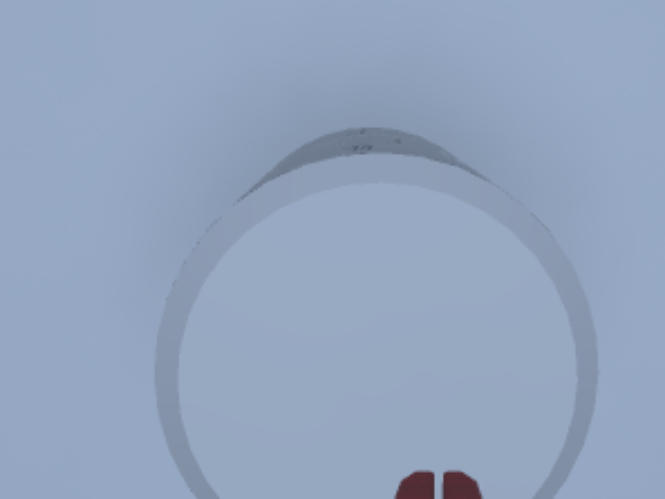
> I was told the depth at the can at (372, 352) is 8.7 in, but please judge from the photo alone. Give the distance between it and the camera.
6.5 in
